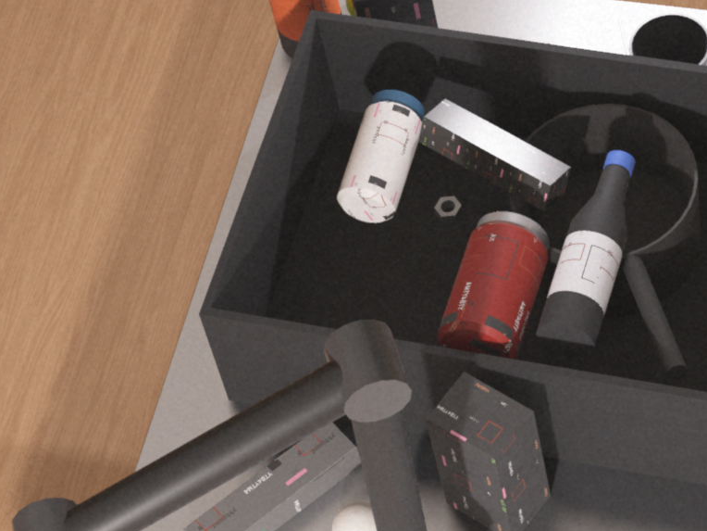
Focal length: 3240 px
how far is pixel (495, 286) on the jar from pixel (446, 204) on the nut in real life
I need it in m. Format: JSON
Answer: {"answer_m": 0.29}
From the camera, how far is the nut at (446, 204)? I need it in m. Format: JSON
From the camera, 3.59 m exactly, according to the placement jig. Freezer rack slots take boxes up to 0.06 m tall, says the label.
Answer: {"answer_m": 3.59}
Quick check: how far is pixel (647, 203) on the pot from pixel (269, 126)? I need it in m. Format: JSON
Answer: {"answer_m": 0.43}
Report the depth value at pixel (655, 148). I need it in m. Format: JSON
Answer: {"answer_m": 3.53}
